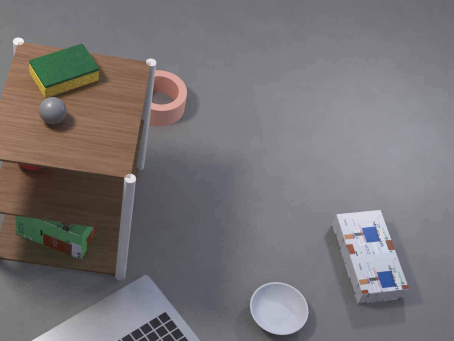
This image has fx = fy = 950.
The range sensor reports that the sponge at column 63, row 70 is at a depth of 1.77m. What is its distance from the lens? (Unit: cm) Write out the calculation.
Depth = 177.0 cm (given)
Answer: 177.0 cm
